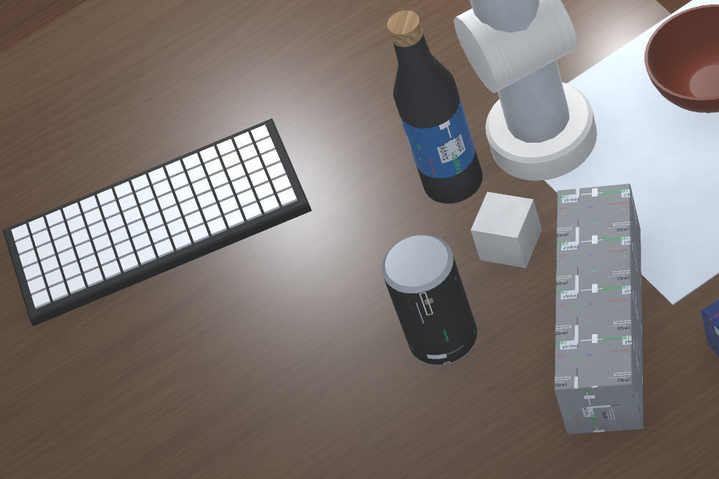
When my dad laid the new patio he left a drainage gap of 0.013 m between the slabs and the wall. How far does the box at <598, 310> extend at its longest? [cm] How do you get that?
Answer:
Depth: about 216.3 cm
Edge pixels: (595, 187), (599, 431)
Apparent span = sqrt((599 - 595)^2 + (431 - 187)^2) = 244 px
Focal length: about 2380 px
Real span = depth * apparent span / focal length = 216.3 * 244 / 2380 = 22.2 cm
